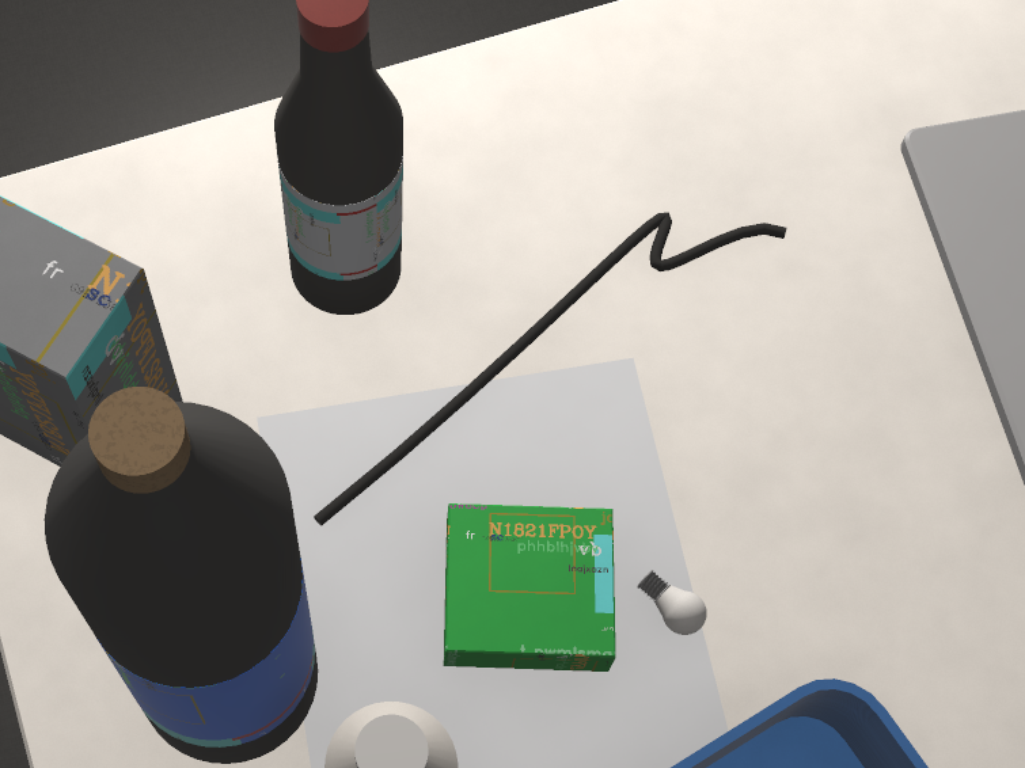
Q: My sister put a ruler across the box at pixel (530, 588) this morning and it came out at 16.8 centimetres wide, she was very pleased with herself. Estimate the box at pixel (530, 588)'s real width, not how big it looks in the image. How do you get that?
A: Real span = 16.8 cm (your figure)
So the width is 16.8 cm.
